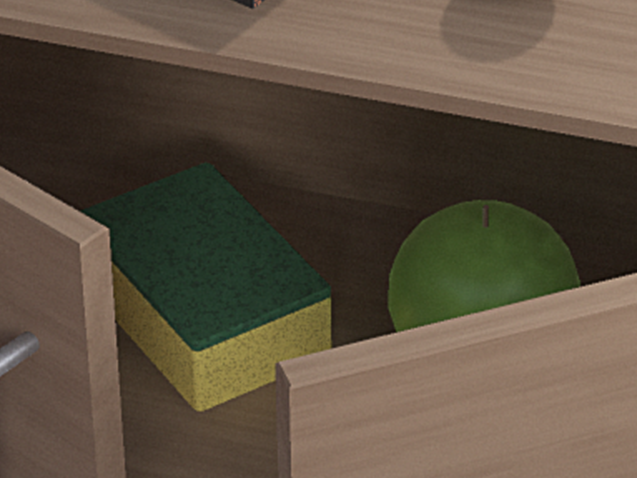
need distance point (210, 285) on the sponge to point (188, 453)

The vector from point (210, 285) on the sponge to point (188, 453) has a length of 7.4 centimetres.

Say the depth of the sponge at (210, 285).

The distance from the camera to the sponge at (210, 285) is 137.2 centimetres.

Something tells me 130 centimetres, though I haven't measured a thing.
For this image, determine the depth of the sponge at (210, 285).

The sponge at (210, 285) is at a depth of 137.2 centimetres.

